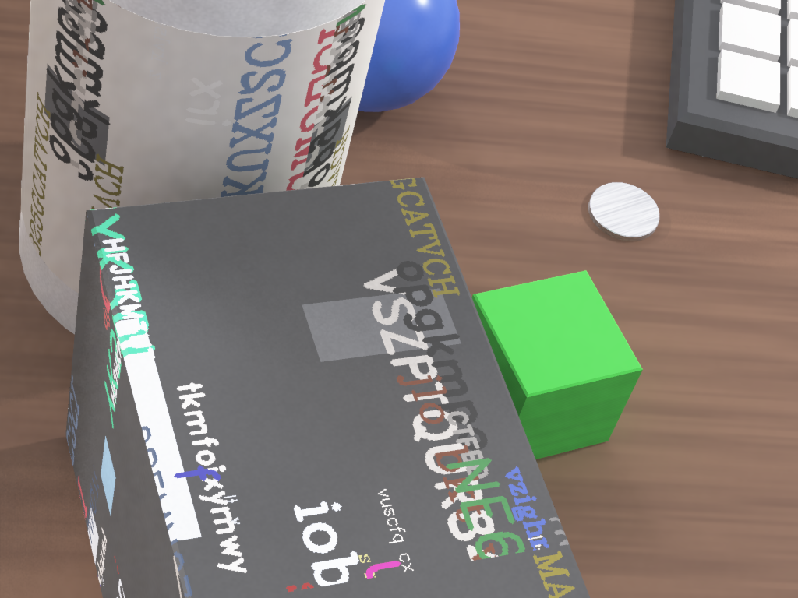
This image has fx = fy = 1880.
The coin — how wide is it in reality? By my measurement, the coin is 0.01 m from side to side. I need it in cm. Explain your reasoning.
True span ≈ 1.0 cm (given)
No estimate is needed, so the answer is 1.0 cm.
